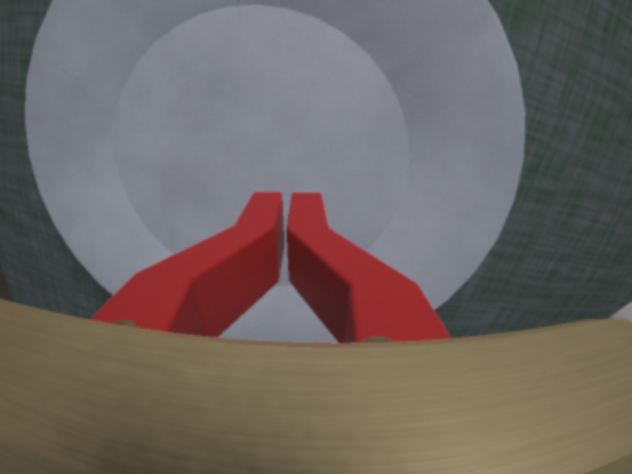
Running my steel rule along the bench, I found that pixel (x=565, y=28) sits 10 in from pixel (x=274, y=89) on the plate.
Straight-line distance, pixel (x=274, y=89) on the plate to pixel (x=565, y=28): 10 in.
